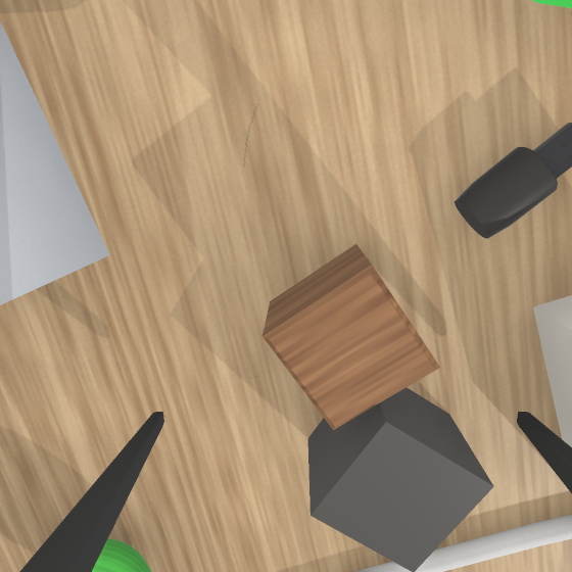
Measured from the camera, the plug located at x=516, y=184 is 104 mm away.
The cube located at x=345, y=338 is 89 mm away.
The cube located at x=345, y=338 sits 89 mm from the camera.
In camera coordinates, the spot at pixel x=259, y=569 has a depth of 140 mm.
